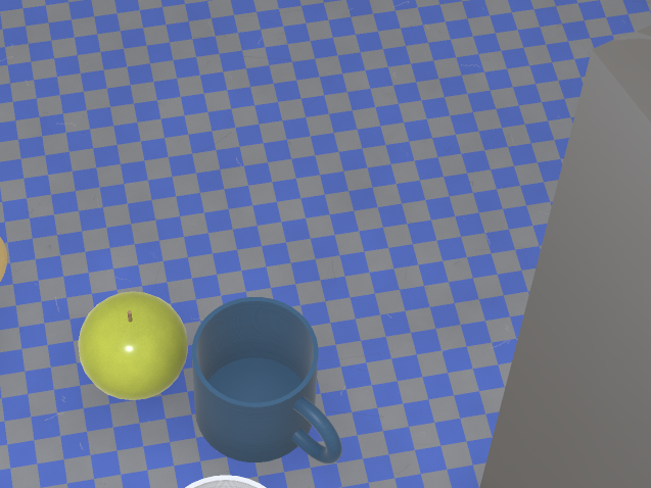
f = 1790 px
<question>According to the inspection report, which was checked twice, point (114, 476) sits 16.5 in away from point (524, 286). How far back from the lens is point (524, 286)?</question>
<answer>Depth: 65.6 in.</answer>
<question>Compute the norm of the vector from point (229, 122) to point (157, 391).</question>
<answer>12.9 in</answer>
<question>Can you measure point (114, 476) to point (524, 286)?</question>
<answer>It comes to 16.5 in.</answer>
